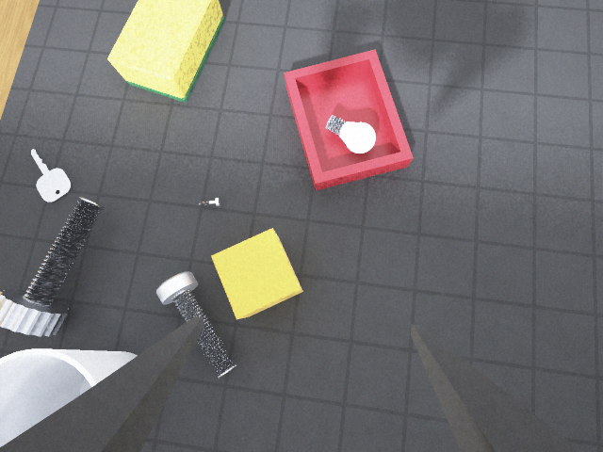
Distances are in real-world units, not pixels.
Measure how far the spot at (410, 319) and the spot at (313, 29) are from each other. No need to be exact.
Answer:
0.28m or so.
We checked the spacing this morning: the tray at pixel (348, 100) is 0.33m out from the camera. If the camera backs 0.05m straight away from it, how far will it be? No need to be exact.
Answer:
It works out to 0.38m.
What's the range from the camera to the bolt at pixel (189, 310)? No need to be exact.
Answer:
The camera is 0.28m from the bolt at pixel (189, 310).
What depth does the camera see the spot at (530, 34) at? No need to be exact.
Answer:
That's 0.34m.
